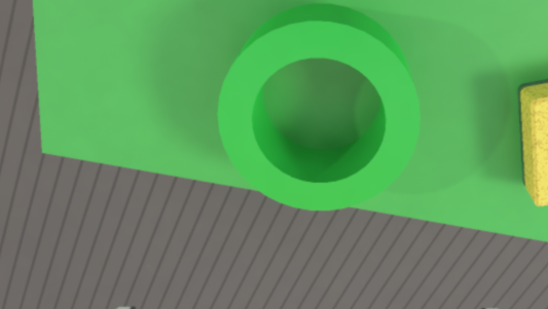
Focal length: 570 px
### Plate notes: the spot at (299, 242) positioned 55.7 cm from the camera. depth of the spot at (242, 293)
Depth: 59.2 cm.

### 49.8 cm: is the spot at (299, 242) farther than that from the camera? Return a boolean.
true

